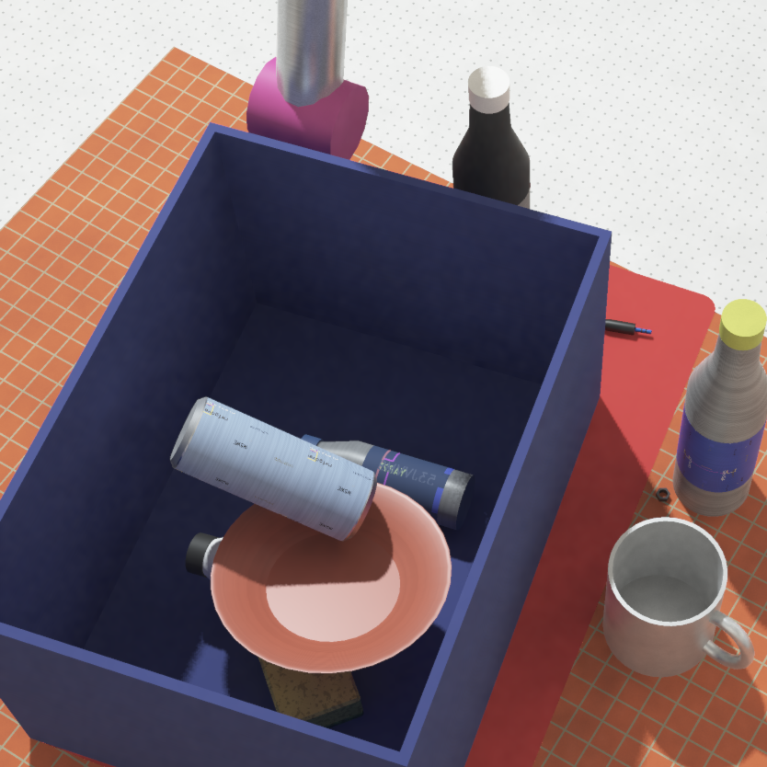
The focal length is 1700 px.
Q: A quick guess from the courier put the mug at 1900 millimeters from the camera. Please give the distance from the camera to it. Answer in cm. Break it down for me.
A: True size ≈ 8.9 cm
Endpoints: (604, 603), (724, 590)
Apparent size = √((724 − 604)² + (603 − 590)²) = 121 px
Depth = focal length × true size ÷ apparent size = 1700 × 8.9 ÷ 121 = 125.0 cm
